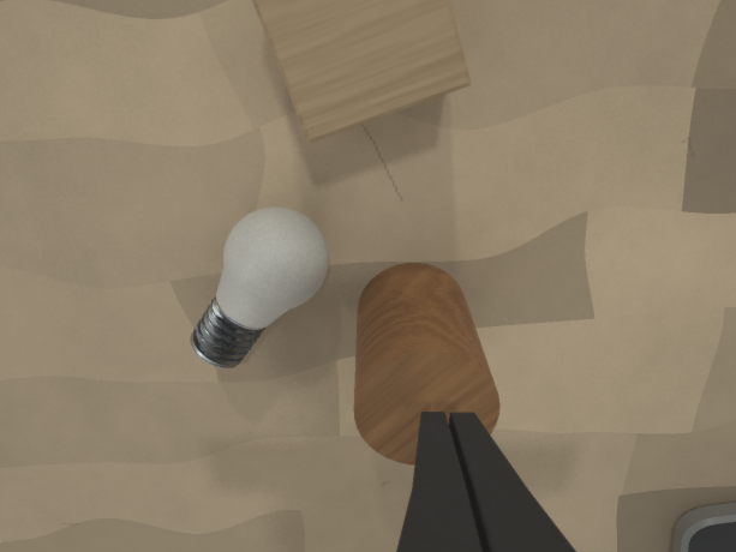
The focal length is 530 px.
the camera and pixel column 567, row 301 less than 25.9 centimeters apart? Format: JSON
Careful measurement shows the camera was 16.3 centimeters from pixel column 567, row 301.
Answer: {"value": true}
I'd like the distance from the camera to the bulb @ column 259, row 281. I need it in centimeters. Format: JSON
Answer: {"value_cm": 12.9}
